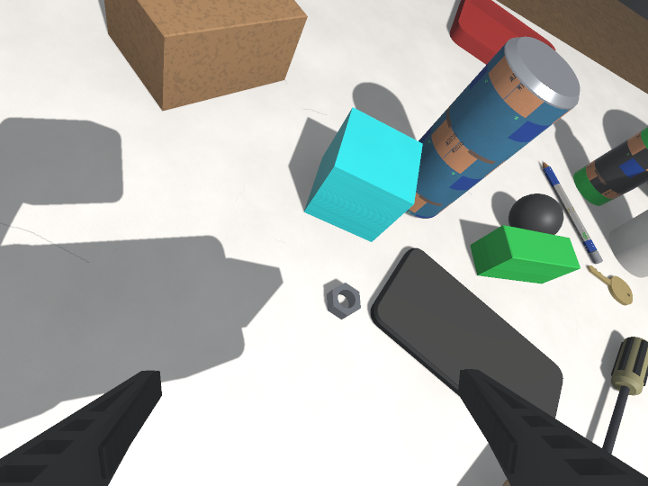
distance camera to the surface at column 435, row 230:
12 inches
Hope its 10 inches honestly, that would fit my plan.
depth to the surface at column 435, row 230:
12 inches
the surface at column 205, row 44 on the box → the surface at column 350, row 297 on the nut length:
7 inches
